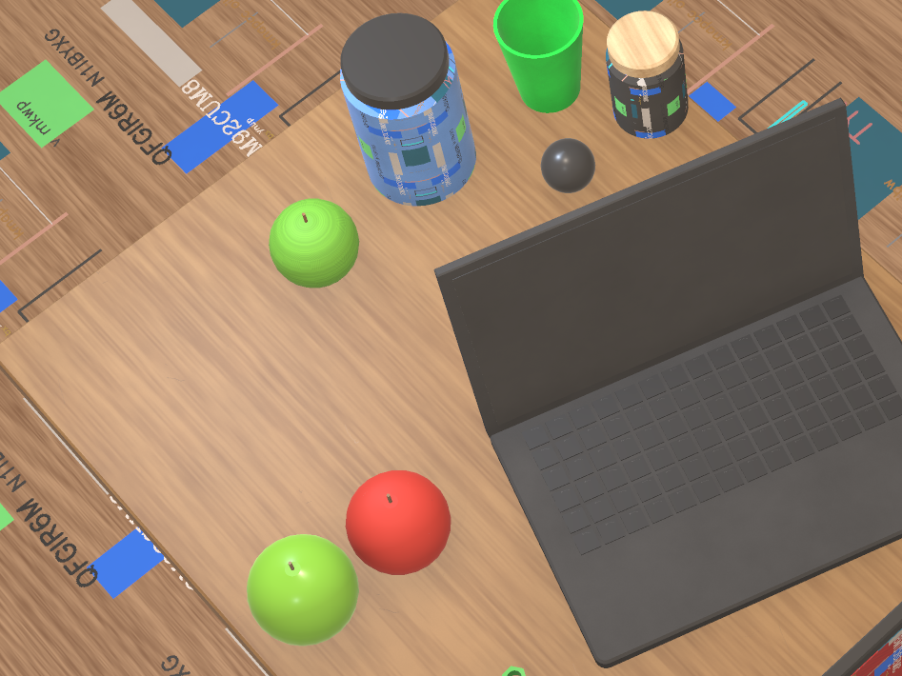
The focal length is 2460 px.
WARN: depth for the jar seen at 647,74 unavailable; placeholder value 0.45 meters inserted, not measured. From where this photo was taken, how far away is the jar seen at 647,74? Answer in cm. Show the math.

Real size ≈ 5.8 cm
Endpoints: (609, 79), (683, 69)
Apparent size = √((683 - 609)² + (79 - 69)²) = 75 px
Distance from the camera = focal length · real size / apparent size = 2460 · 5.8 / 75 = 190.2 cm
